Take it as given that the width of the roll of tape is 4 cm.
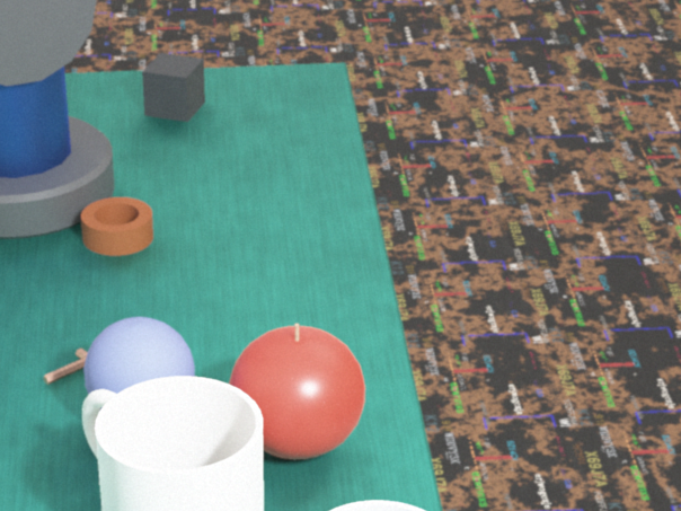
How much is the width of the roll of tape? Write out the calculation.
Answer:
Physical size = 4.0 cm (your figure)
No estimate is needed, so the answer is 4.0 cm.
